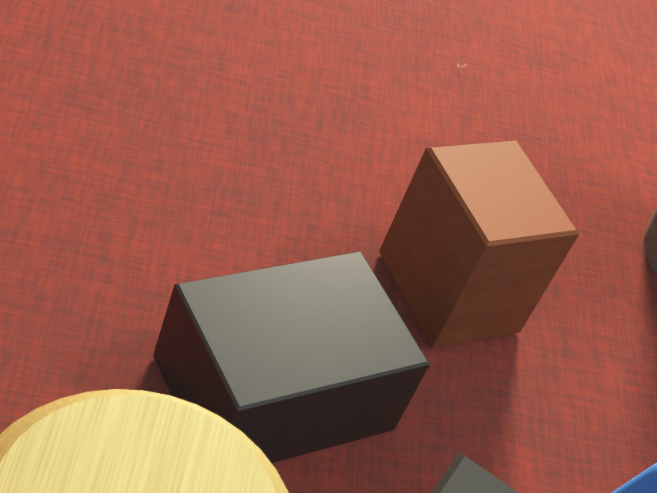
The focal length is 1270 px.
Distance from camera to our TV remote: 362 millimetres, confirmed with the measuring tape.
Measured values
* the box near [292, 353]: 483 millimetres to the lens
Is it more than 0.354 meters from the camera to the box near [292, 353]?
Yes
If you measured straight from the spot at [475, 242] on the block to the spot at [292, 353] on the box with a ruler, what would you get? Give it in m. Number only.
0.097
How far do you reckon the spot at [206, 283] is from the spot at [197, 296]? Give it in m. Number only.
0.008
